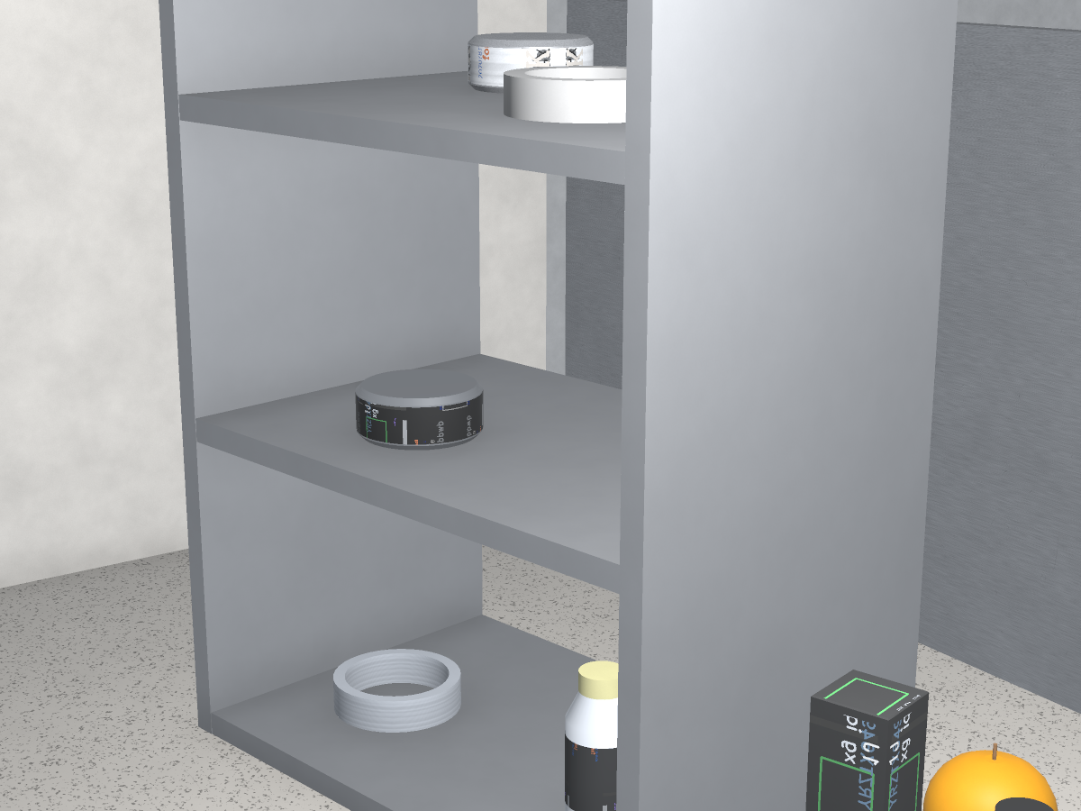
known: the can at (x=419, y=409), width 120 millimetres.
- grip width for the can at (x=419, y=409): 120 millimetres.
